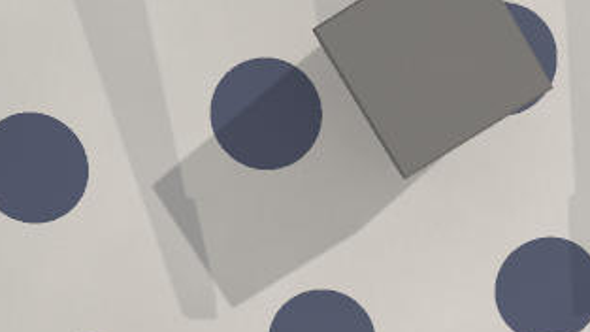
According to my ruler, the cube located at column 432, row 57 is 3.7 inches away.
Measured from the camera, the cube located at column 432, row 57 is 3.7 inches away.
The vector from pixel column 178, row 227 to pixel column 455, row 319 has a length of 1.9 inches.
